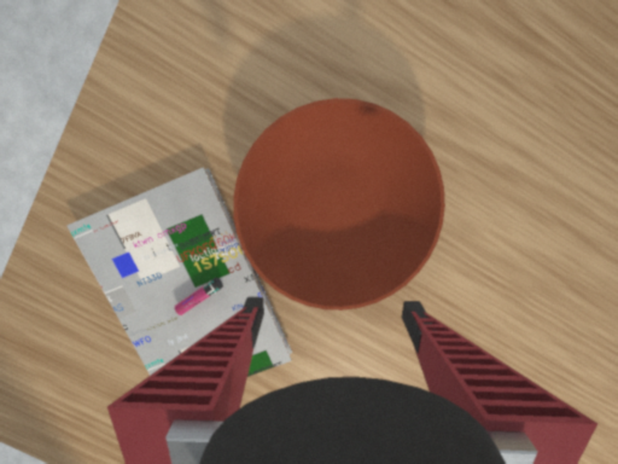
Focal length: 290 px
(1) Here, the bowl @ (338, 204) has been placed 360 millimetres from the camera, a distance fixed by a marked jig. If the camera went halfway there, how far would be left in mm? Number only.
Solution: 180
